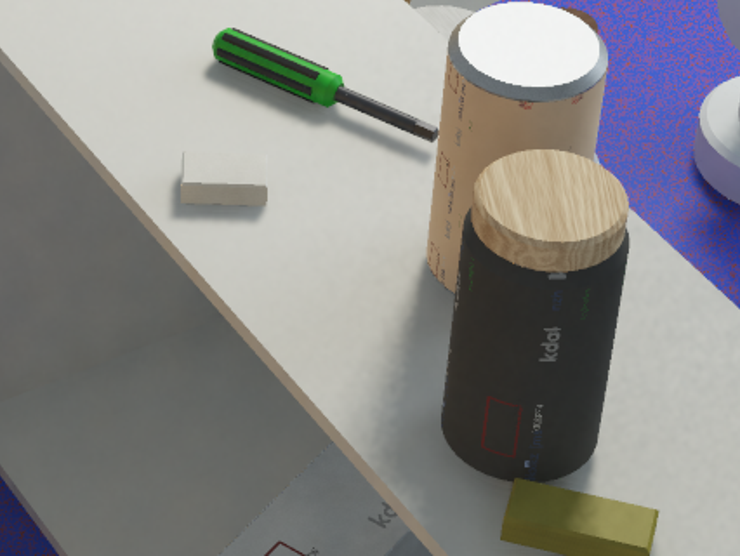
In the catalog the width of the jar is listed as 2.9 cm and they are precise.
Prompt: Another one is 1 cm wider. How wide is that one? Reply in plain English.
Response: It works out to 3.9 cm.

